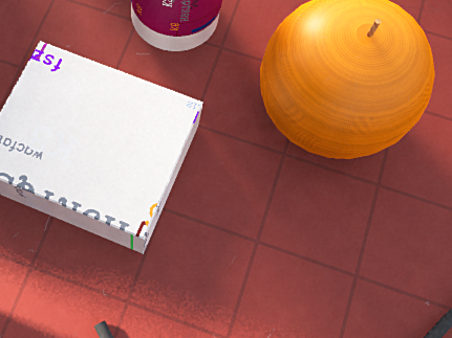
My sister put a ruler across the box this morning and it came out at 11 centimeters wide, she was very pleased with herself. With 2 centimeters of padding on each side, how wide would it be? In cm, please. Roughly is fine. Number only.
15
